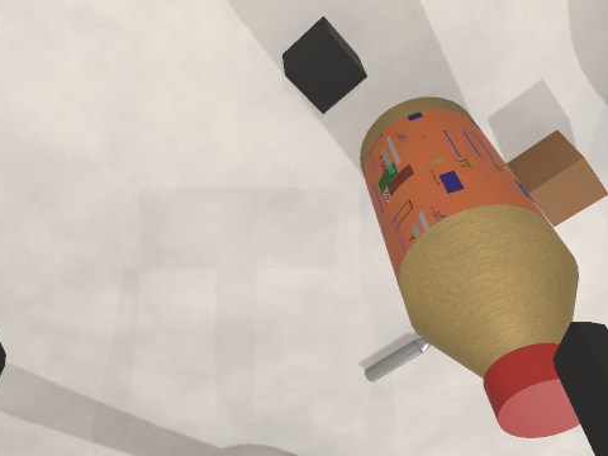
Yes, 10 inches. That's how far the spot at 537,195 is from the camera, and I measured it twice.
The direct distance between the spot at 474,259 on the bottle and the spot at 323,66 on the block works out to 3.7 inches.
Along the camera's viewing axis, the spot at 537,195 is 10 inches out.
